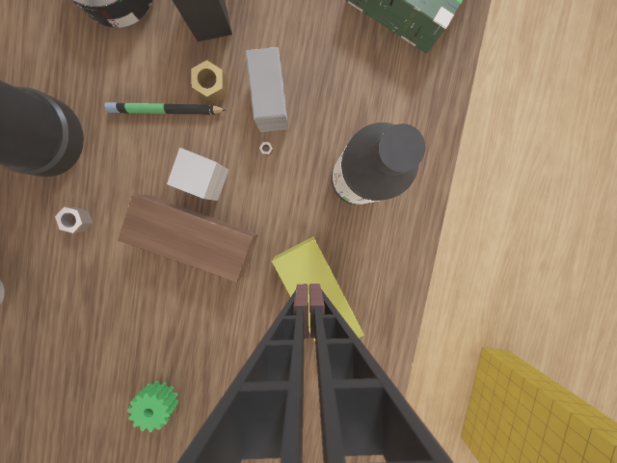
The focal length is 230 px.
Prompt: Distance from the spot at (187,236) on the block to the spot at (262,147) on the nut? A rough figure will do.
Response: About 13 centimeters.

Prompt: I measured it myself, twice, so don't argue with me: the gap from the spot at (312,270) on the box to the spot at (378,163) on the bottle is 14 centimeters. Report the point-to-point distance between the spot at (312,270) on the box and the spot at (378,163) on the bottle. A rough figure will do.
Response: 14 centimeters.

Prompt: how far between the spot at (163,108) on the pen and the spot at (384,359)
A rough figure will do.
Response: About 41 centimeters.

